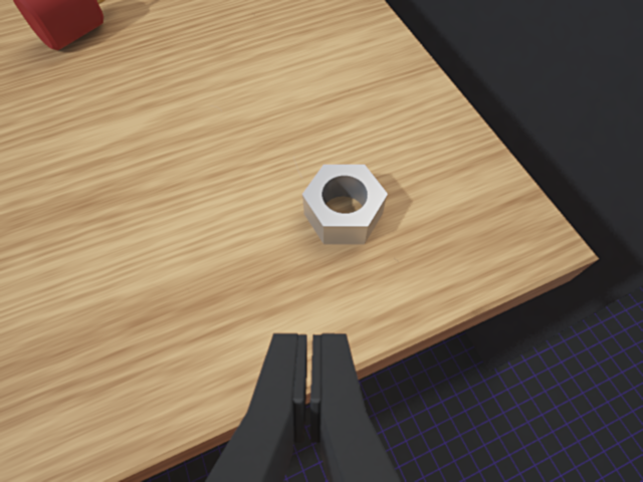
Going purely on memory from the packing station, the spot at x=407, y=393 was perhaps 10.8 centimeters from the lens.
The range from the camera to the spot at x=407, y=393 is 73.2 centimeters.
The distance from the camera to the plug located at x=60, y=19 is 23.8 centimeters.
